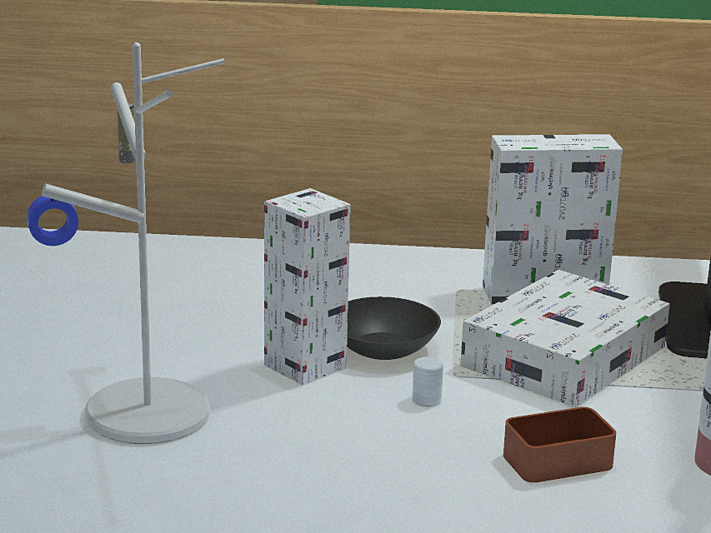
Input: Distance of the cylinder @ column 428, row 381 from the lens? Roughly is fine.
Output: 1.7 meters
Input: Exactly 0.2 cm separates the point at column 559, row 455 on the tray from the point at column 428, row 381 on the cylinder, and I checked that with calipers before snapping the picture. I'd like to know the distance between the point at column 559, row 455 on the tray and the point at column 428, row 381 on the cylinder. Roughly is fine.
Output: That 0.2 cm doesn't fit this picture. I'd estimate 0.2 meters.
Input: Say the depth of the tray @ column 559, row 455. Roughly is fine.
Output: 1.5 meters
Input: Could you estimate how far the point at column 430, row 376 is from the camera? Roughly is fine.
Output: 1.7 meters
